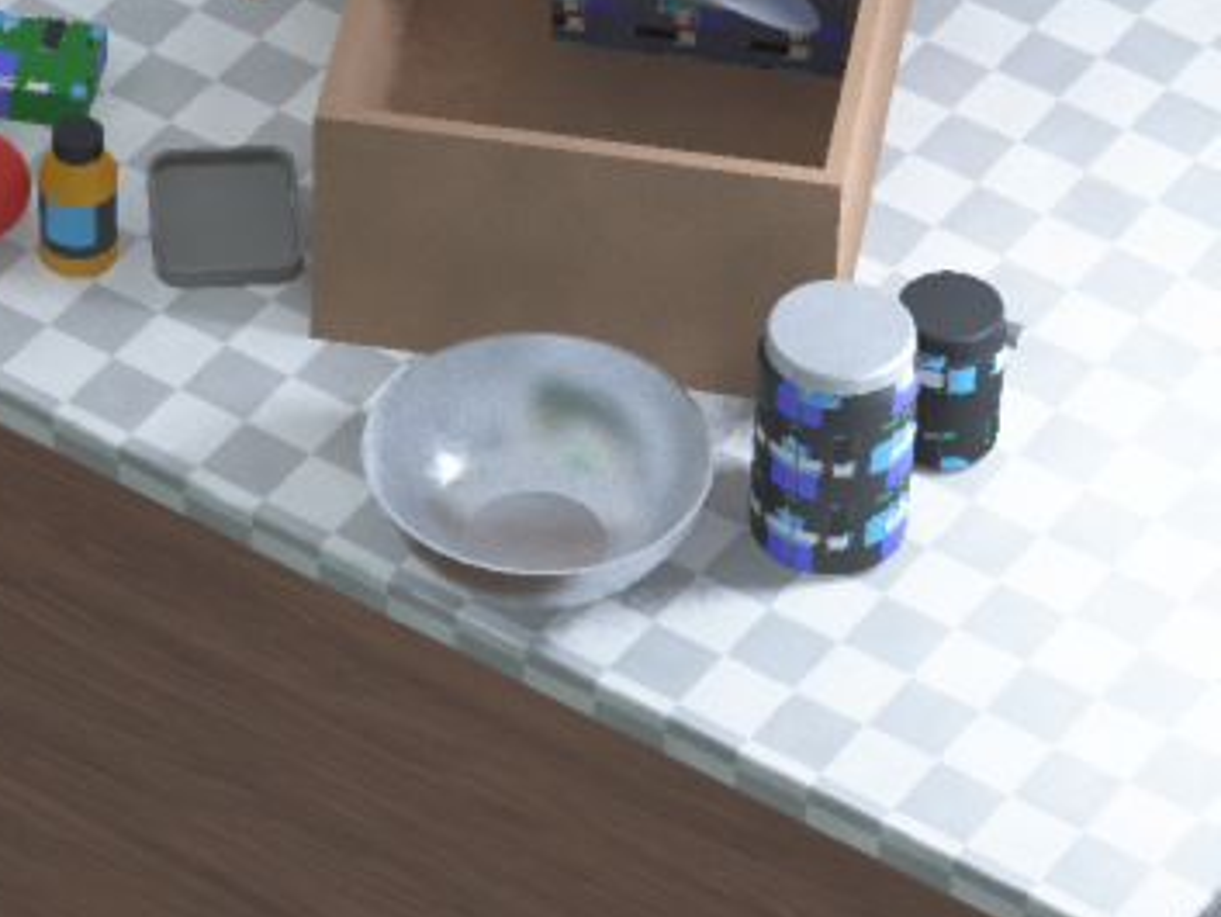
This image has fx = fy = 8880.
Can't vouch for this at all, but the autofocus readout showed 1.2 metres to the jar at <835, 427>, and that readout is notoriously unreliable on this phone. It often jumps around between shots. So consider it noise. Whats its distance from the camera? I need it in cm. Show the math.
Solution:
Physical span ≈ 16.6 cm
Opposite edges: (823, 573), (844, 283)
Span in pixels = √((844 - 823)² + (573 - 283)²) = 291 px
Depth = focal length × physical span / span in pixels = 8880 × 16.6 / 291 = 506.6 cm
